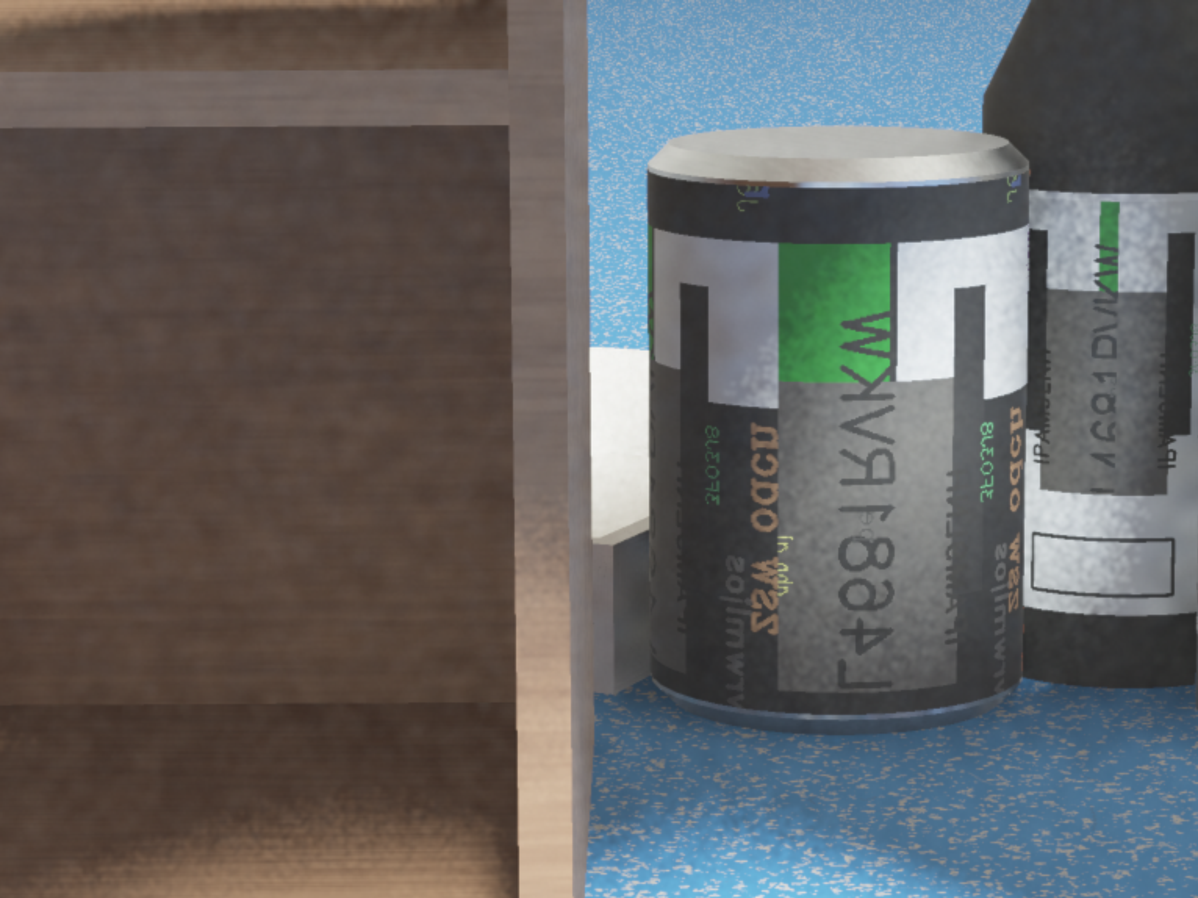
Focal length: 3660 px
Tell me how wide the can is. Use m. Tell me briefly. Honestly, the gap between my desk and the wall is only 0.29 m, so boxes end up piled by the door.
roughly 0.072 m

